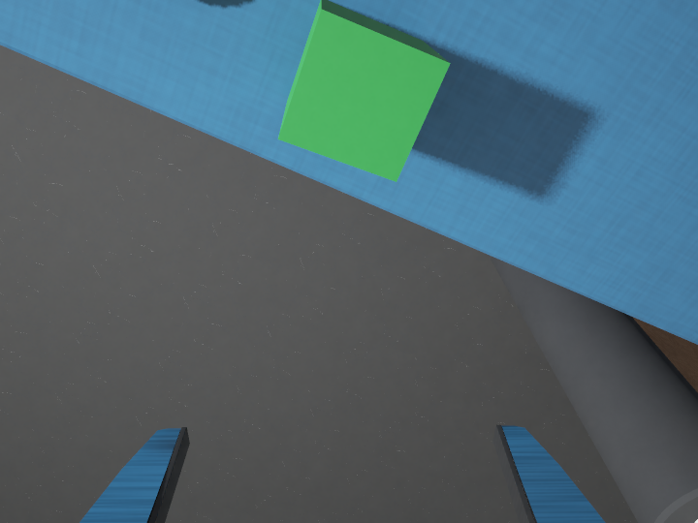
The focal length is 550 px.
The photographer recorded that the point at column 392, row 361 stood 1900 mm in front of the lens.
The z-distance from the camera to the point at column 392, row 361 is 1900 mm.
